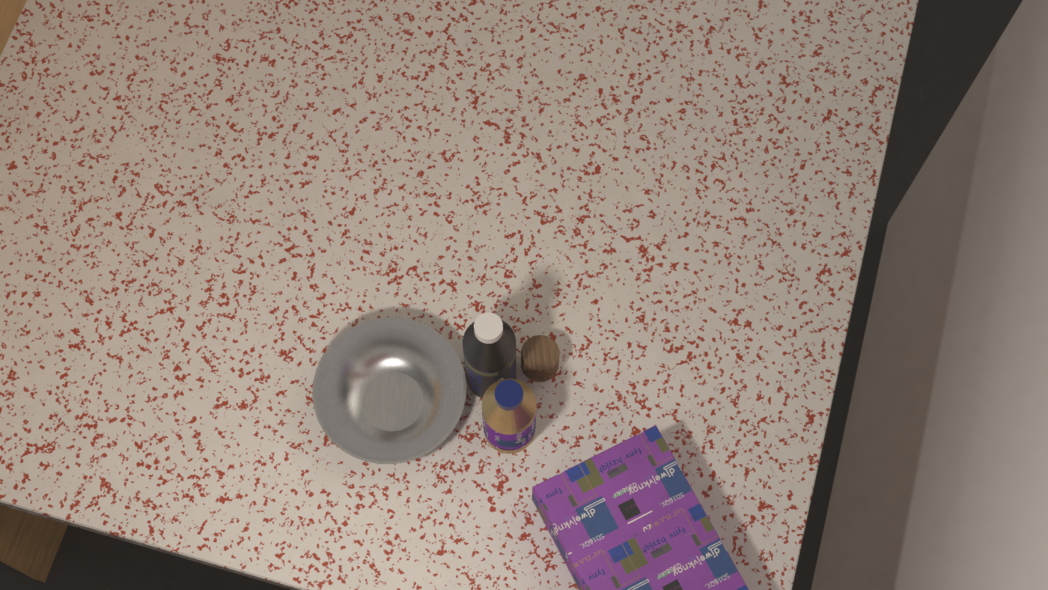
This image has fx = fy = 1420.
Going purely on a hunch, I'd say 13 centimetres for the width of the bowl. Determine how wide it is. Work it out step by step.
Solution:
Distance: about 158.8 cm
Edge pixels: (312, 390), (465, 390)
Apparent size = 465 - 312 = 153 px
Actual size = distance * apparent size / focal length = 158.8 * 153 / 1420 = 17.1 cm
